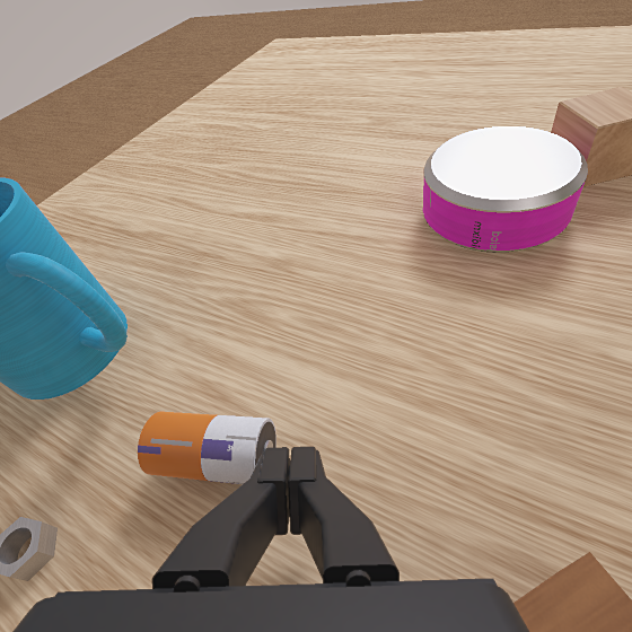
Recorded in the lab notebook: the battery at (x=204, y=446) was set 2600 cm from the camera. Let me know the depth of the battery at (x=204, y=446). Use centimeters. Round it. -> About 15 cm, going by the photo. Is 2600 cm a typo?
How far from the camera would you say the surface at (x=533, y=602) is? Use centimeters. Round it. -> ~10 cm.
